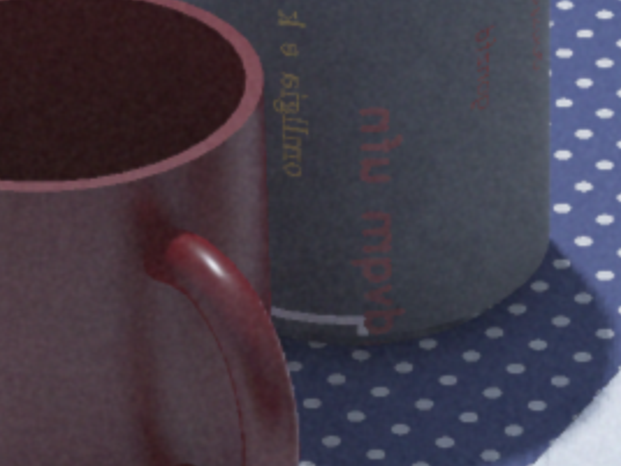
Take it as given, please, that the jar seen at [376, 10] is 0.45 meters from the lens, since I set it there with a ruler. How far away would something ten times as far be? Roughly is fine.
4.5 meters
